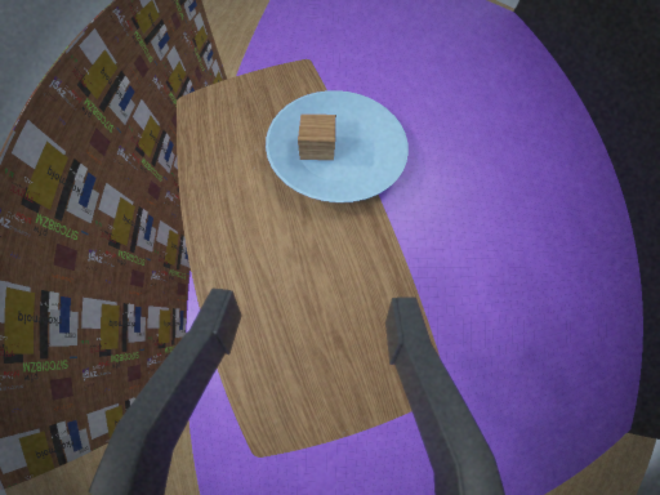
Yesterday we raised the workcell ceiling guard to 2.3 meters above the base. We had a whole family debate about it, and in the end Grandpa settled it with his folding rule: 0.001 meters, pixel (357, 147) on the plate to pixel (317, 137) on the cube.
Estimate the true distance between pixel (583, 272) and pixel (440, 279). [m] approx. 0.292 meters
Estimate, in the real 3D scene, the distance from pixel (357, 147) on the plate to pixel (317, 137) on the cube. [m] I think there's been a mix-up: it looks like 0.067 meters, not 0.001 meters.
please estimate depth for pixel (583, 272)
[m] approx. 0.289 meters
